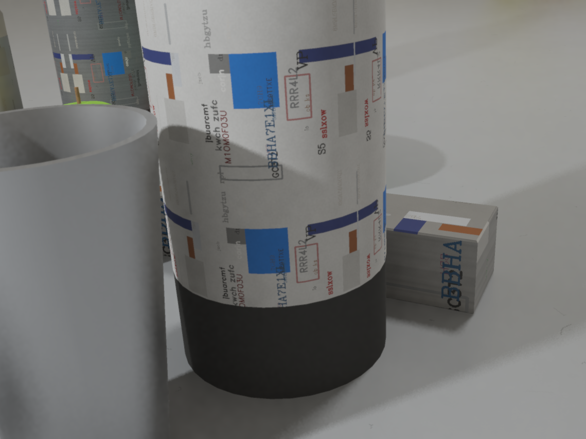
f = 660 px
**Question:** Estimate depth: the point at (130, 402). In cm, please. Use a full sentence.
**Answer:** The point at (130, 402) has a depth from the camera of 19.4 cm.

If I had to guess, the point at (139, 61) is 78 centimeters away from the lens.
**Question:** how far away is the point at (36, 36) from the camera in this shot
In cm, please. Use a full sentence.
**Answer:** Seen from the camera, the point at (36, 36) lies at a depth of 146.3 cm.

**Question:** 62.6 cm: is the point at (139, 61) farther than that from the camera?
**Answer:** Nope

